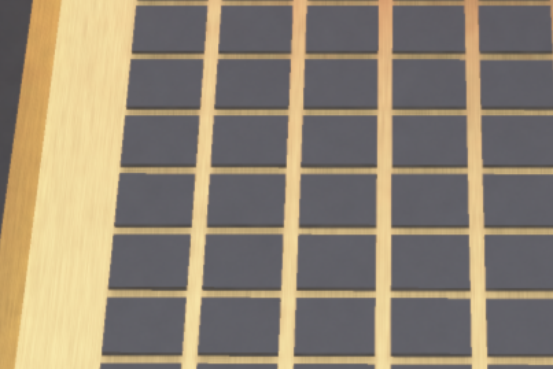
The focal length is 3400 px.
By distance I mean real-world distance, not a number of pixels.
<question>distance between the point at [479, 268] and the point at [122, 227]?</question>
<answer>7.4 cm</answer>
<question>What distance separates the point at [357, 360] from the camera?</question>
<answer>67.1 cm</answer>
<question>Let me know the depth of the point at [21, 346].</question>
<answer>67.6 cm</answer>
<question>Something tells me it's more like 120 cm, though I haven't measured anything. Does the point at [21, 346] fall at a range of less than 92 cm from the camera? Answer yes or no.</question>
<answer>yes</answer>
